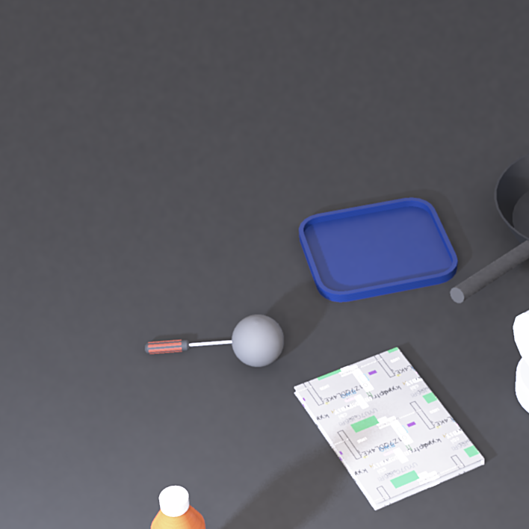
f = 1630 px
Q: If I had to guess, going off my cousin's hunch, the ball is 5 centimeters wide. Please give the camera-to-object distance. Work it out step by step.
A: Real span ~ 6.5 cm
Edges: (231, 340), (283, 340)
Span in the image = 283 - 231 = 52 px
Distance from the camera = focal length * real span / span in the image = 1630 * 6.5 / 52 = 203.8 cm
